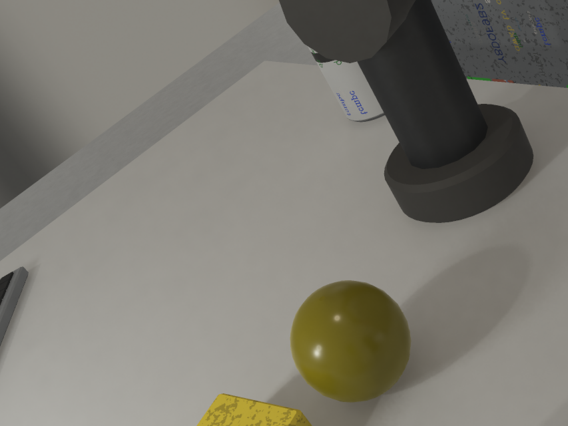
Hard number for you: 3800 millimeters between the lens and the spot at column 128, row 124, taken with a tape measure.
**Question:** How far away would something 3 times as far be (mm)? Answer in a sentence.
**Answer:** That would be 11400 millimeters.

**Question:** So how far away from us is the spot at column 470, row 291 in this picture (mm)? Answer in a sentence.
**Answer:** The camera is separated from the spot at column 470, row 291 by 358 millimeters.

